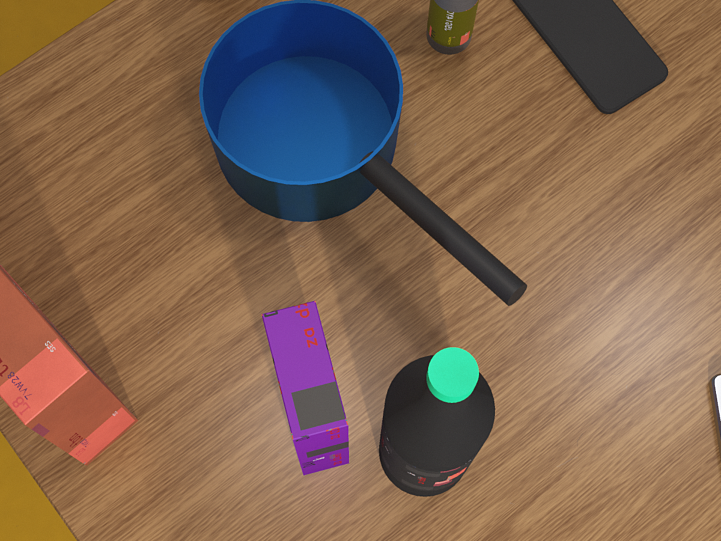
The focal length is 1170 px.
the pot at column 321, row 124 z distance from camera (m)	1.063
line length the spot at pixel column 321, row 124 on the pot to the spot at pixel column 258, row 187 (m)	0.118
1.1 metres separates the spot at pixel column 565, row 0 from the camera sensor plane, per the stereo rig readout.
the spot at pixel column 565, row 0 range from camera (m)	1.1
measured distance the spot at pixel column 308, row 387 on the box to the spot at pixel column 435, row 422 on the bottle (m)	0.103
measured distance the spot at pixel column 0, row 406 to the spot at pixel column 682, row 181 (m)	0.629
